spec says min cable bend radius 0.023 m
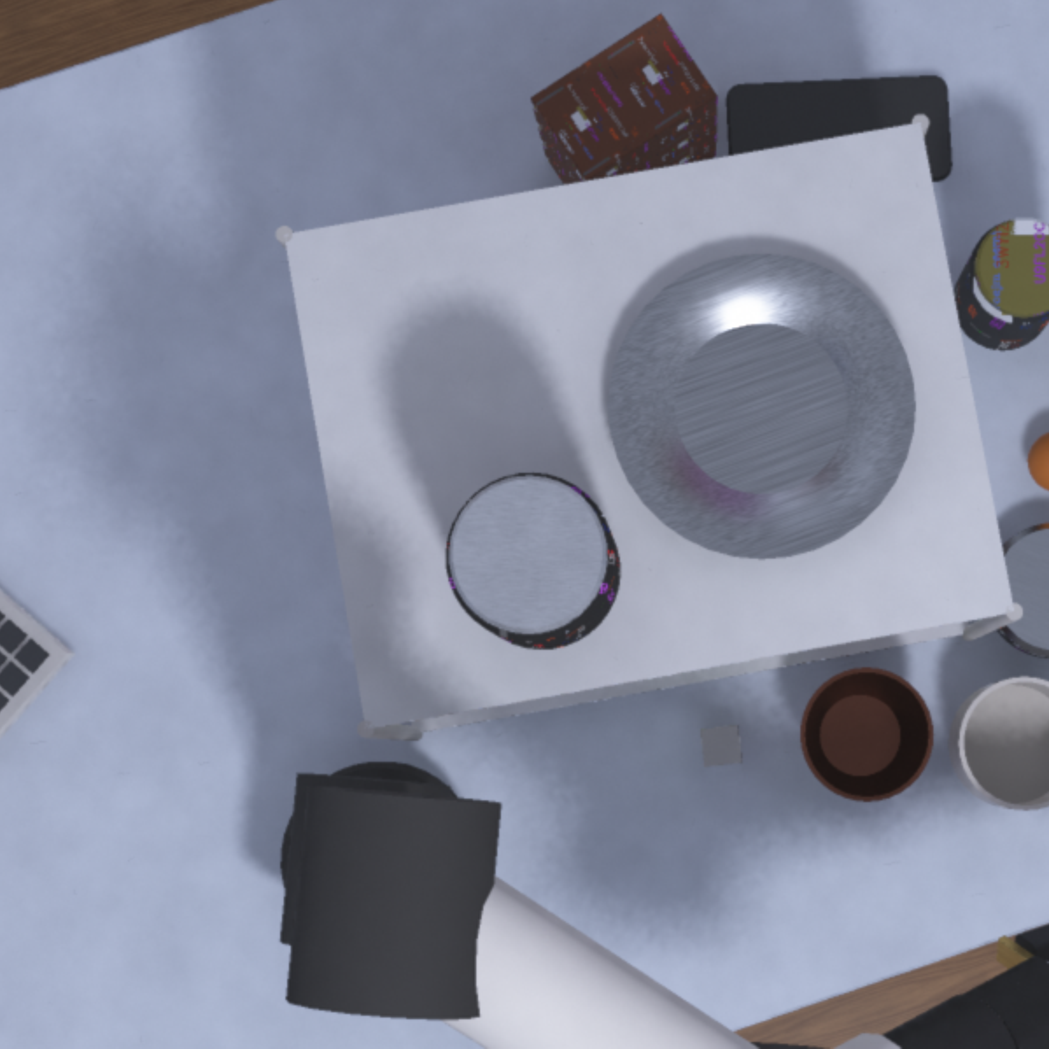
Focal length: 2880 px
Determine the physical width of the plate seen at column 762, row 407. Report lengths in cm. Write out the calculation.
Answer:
Distance ≈ 157.6 cm
Endpoints: (654, 298), (869, 514)
Size in the image = √((869 − 654)² + (514 − 298)²) = 305 px
Real size = distance × size in the image ÷ focal length = 157.6 × 305 ÷ 2880 = 16.7 cm
